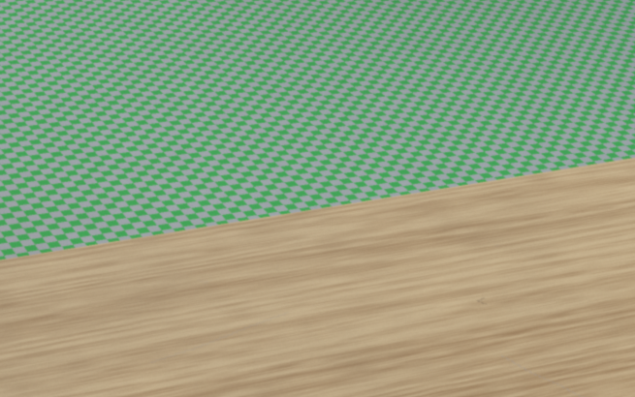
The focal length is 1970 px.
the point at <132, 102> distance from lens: 255.7 cm
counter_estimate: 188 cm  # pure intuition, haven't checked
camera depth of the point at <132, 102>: 255.7 cm
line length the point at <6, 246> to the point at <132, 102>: 42.3 cm
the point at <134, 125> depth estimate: 249.5 cm
